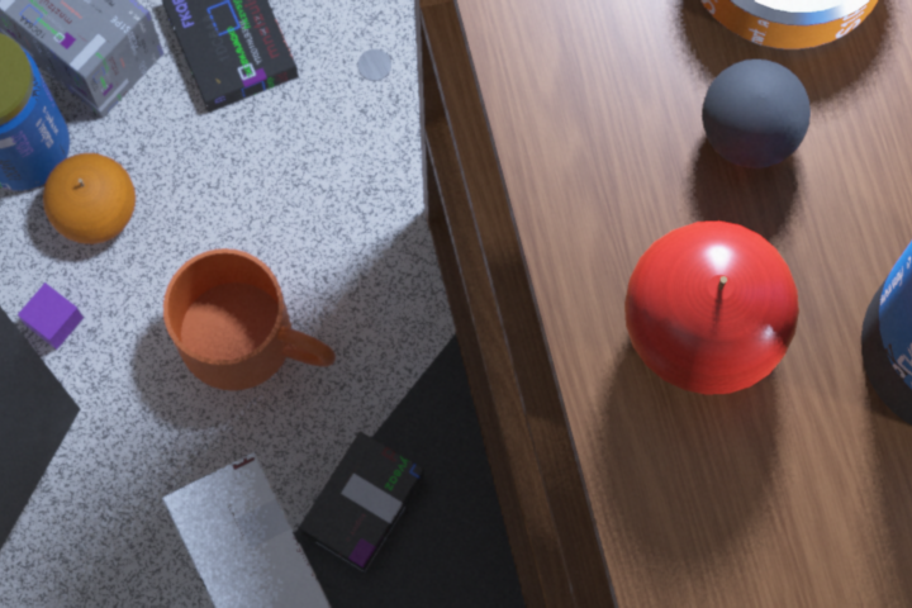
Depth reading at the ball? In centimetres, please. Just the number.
86.2
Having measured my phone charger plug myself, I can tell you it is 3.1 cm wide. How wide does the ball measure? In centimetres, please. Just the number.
4.3
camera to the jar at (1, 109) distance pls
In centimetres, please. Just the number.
136.9
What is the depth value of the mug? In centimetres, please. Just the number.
147.4
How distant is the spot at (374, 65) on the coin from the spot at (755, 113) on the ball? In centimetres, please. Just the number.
69.3
